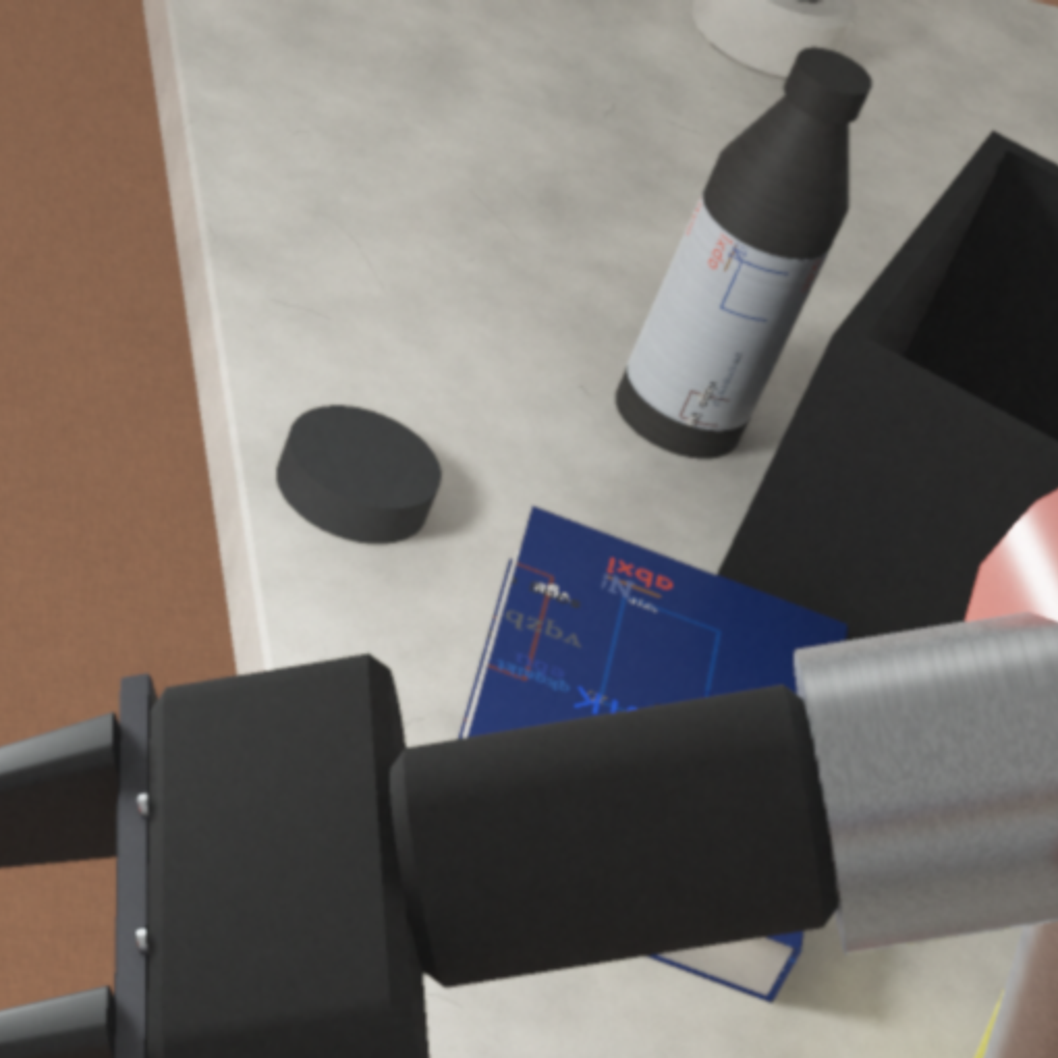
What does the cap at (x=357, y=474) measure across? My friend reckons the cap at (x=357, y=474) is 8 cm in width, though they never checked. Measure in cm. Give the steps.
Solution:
Depth: about 119.1 cm
Endpoints: (285, 445), (429, 503)
Apparent span = sqrt((429 - 285)^2 + (503 - 445)^2) = 155 px
Focal length: about 3310 px
Real span = depth * apparent span / focal length = 119.1 * 155 / 3310 = 5.6 cm
